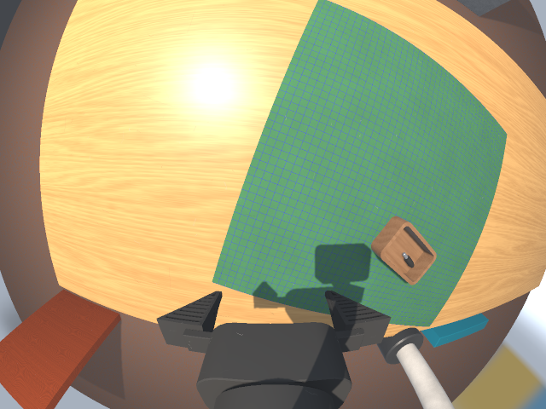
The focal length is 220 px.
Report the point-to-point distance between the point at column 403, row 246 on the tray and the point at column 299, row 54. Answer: That's roughly 29.6 cm.
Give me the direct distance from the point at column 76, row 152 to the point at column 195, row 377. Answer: Roughly 221.3 cm.
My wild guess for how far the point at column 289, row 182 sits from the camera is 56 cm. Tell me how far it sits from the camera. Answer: About 25.6 cm from the camera.
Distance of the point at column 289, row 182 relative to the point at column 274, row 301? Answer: Roughly 16.8 cm.
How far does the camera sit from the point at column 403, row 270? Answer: Depth: 28.2 cm.
